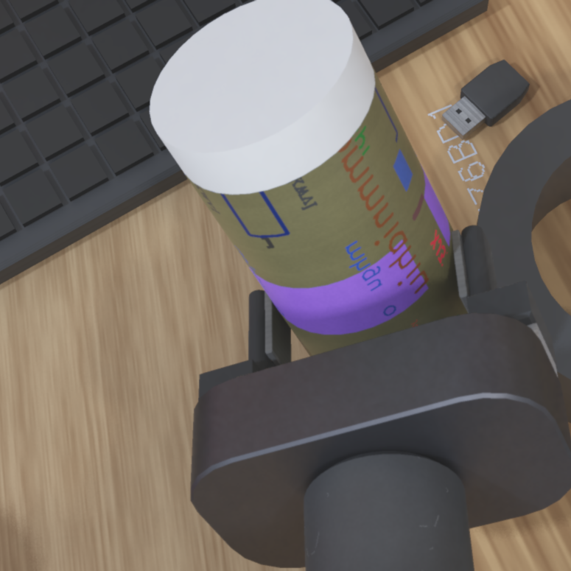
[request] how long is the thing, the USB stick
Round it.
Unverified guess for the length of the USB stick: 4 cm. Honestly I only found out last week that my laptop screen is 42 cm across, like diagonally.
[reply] Approximately 3 cm.
